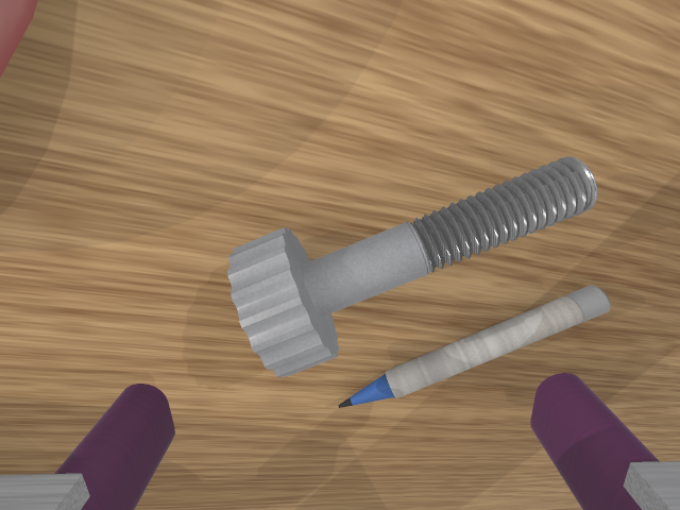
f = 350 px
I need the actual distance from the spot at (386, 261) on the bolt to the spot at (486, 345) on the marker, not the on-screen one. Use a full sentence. A straight line from the spot at (386, 261) on the bolt to the spot at (486, 345) on the marker would be 73 mm long.
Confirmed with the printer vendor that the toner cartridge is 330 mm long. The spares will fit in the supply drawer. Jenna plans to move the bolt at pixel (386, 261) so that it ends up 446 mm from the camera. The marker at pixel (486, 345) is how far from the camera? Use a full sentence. The depth of the marker at pixel (486, 345) is 137 mm.
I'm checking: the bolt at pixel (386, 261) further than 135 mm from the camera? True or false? false
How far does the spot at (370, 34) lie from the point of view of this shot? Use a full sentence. The distance from the camera to the spot at (370, 34) is 86 mm.
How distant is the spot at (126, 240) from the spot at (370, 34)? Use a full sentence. The vector from the spot at (370, 34) to the spot at (126, 240) has a length of 87 mm.
